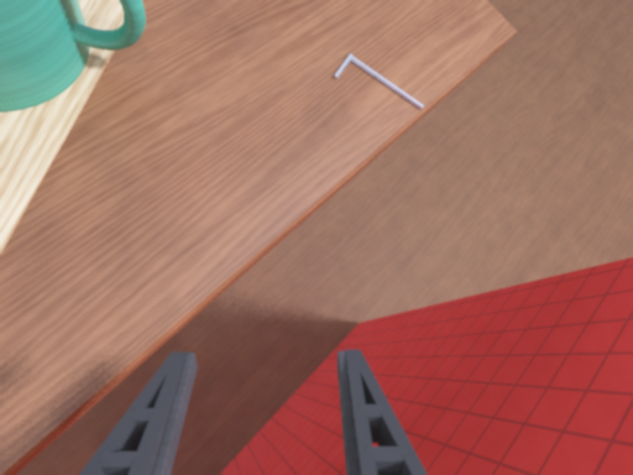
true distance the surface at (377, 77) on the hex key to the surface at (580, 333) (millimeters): 295
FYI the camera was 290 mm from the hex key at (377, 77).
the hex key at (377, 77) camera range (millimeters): 290
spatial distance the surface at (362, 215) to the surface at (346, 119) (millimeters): 953
